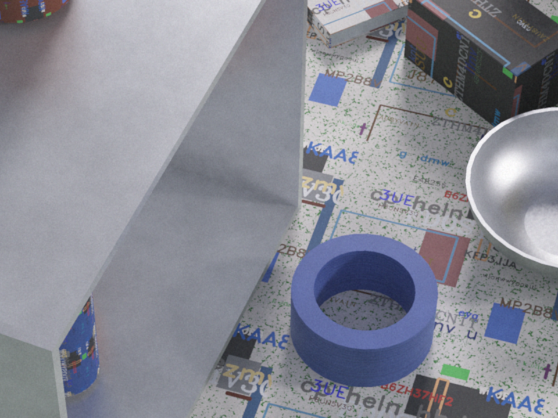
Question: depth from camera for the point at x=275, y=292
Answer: 1.52 m

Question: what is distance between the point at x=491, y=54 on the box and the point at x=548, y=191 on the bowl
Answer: 0.12 m

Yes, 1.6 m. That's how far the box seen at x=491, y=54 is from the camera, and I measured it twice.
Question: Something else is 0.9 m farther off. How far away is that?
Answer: 2.5 m

